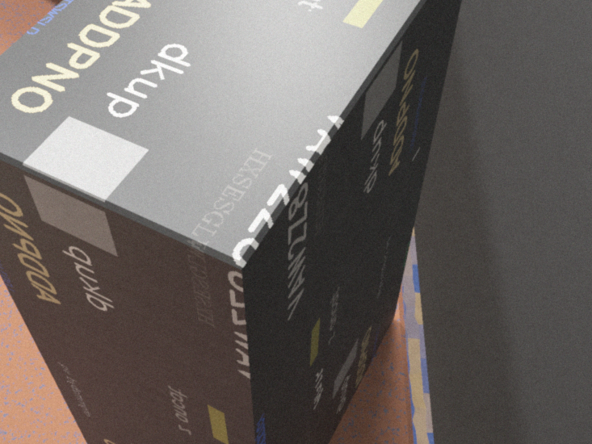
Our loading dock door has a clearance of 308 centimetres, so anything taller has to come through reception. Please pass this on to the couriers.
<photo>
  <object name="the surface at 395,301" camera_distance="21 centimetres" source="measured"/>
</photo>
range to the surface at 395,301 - 21 centimetres
